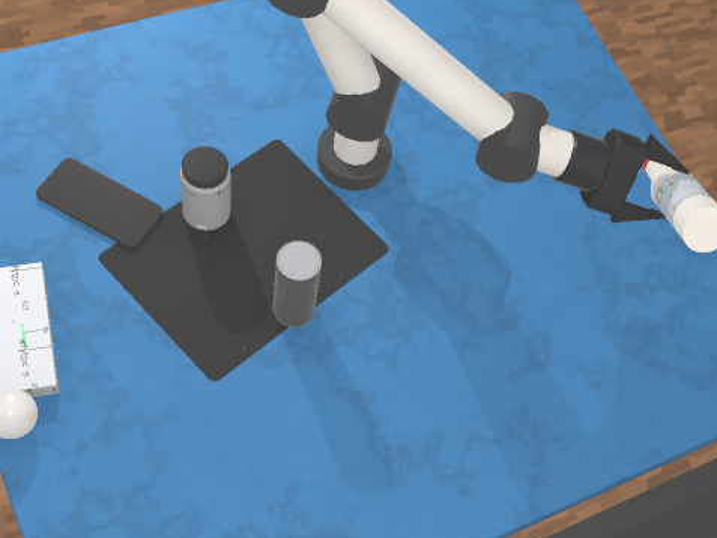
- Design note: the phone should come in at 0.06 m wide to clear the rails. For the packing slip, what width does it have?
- 0.07 m
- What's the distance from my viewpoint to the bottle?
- 1.38 m
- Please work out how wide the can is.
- 0.05 m
